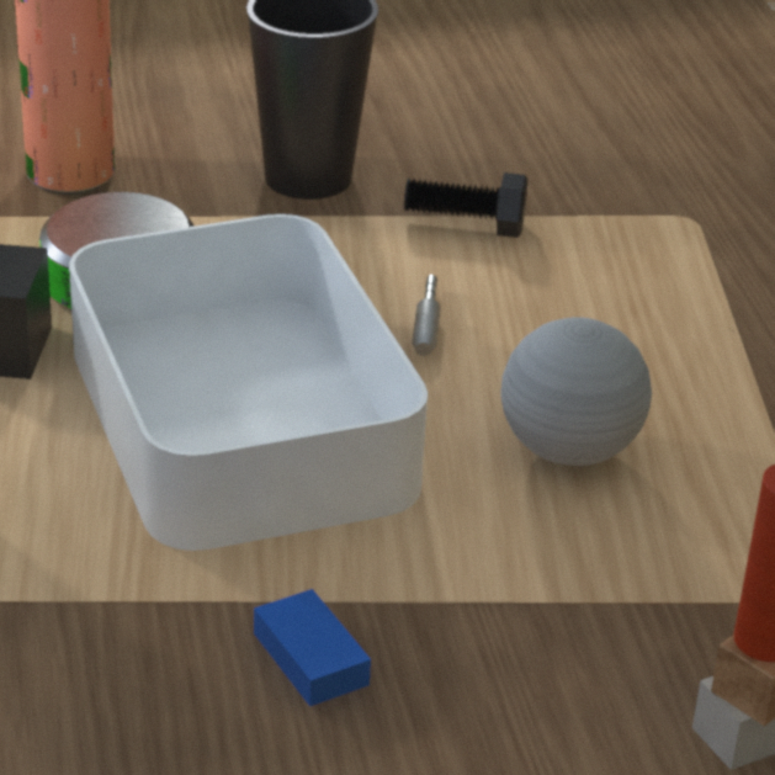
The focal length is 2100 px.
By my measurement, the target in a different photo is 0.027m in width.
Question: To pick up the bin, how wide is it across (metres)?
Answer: 0.154

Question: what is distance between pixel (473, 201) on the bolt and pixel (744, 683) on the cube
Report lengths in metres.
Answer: 0.425

